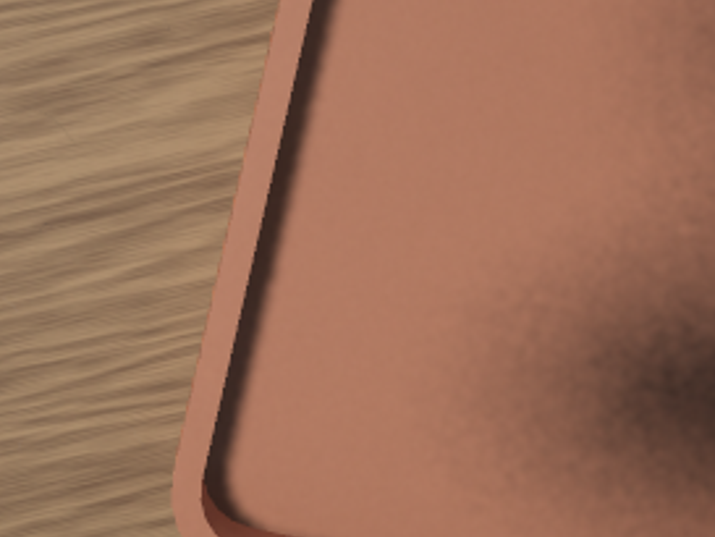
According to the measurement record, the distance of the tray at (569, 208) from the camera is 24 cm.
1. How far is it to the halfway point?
It works out to 12 cm.
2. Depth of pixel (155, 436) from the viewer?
24.3 cm from the camera.
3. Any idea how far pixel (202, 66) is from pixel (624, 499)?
I get 9.7 cm.
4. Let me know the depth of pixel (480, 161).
23.8 cm.
